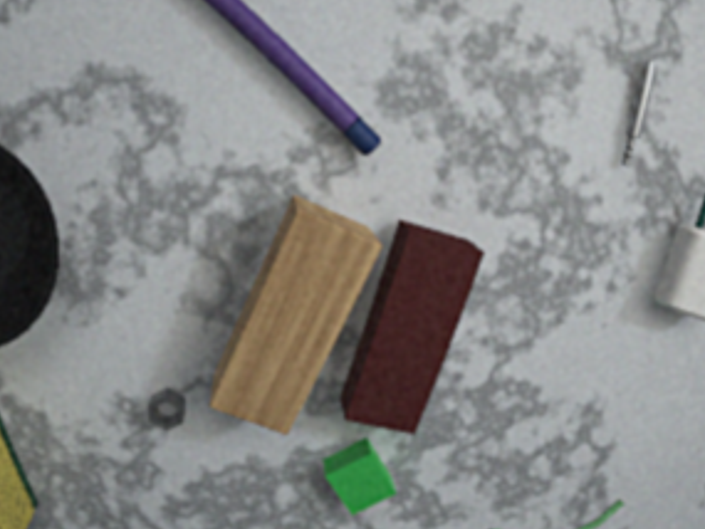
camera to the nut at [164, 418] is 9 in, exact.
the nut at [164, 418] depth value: 9 in
